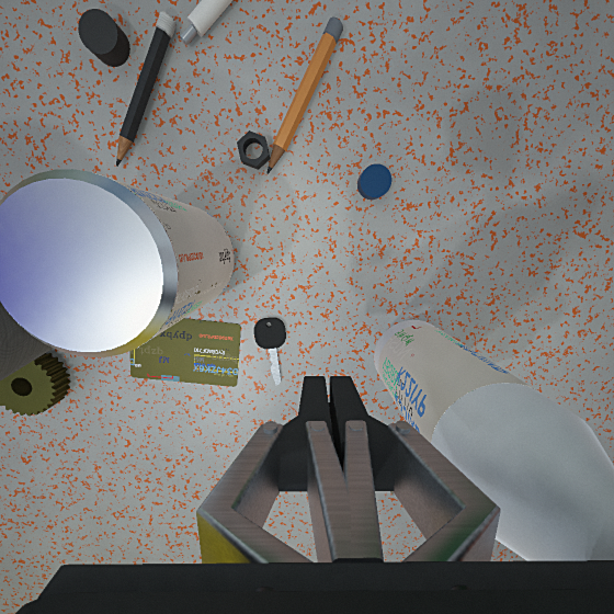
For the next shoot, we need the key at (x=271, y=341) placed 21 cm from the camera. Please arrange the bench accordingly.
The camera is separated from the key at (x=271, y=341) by 23 cm.
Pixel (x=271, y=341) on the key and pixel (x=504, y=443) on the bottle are 16 cm apart.
